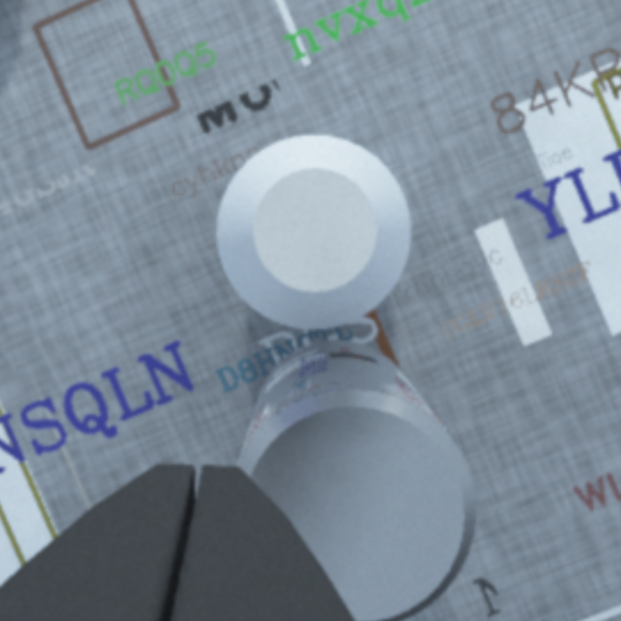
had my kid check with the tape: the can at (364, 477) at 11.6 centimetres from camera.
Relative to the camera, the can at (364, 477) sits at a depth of 11.6 centimetres.
